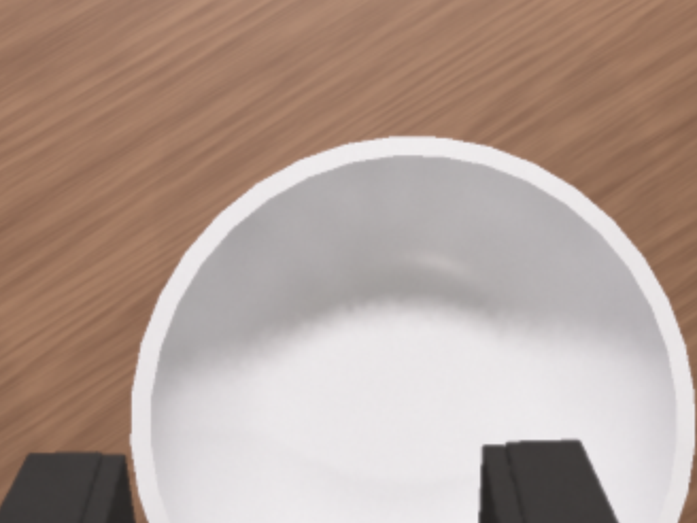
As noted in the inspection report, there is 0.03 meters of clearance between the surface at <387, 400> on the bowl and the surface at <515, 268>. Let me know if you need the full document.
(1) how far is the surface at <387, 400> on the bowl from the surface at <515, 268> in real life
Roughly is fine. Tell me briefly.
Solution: It comes to 0.03 meters.
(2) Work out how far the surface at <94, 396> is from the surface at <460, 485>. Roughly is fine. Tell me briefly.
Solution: Straight line: 0.06 meters.
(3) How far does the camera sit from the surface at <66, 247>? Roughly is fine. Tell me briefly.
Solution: It's 0.17 meters away.
